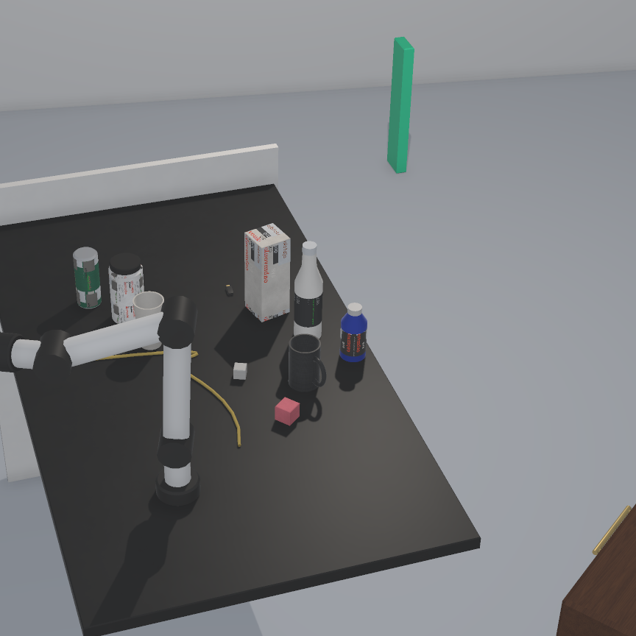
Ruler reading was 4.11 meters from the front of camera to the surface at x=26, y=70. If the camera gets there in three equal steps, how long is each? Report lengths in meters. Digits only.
1.37
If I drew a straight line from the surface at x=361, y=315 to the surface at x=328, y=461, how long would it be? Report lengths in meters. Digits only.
0.26
